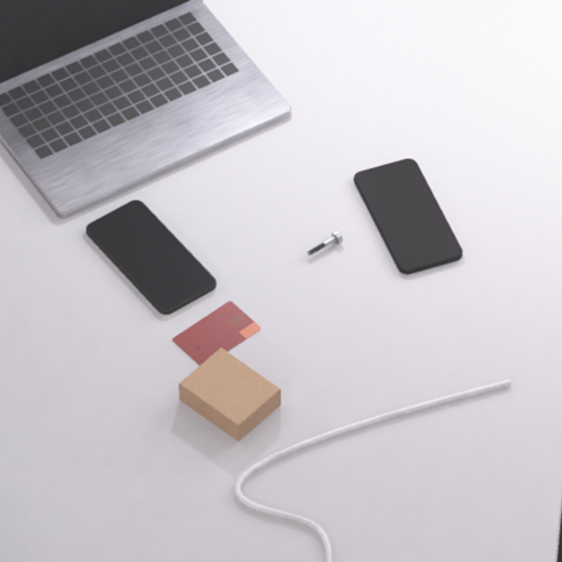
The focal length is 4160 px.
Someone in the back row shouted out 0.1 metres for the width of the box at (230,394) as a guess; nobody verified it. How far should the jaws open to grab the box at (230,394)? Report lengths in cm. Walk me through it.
Distance from the camera ~ 451.2 cm
Edge pixels: (195, 370), (264, 418)
Span in the image = sqrt((264 - 195)**2 + (418 - 370)**2) = 84 px
Actual span = distance from the camera * span in the image / focal length = 451.2 * 84 / 4160 = 9.1 cm
